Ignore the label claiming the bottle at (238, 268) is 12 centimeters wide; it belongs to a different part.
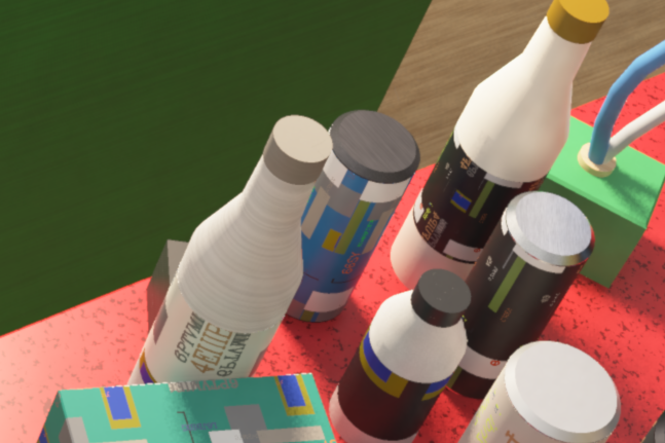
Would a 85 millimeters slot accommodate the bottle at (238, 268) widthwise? yes
